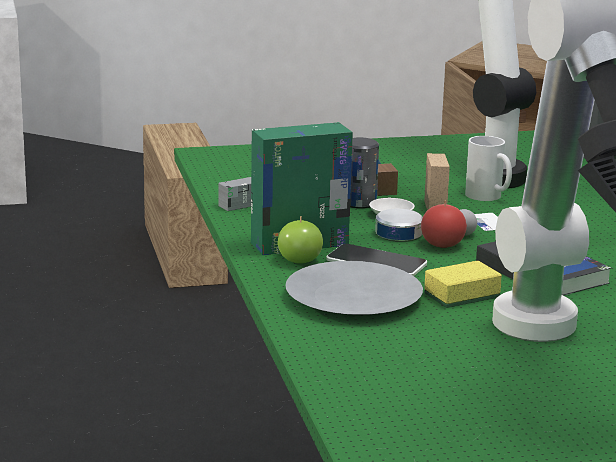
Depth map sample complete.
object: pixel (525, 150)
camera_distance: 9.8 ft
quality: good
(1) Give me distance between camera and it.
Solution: 9.8 ft
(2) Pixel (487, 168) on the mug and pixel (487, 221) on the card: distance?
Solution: 0.4 ft
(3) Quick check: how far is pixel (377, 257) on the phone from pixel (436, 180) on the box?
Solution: 0.9 ft
